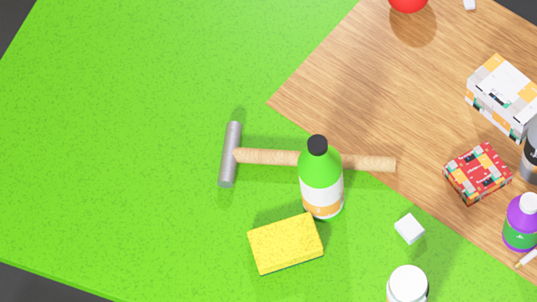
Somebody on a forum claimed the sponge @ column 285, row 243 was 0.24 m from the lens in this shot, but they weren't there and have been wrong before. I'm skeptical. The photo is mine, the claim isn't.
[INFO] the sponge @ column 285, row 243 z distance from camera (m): 1.69
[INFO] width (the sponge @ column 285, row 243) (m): 0.07
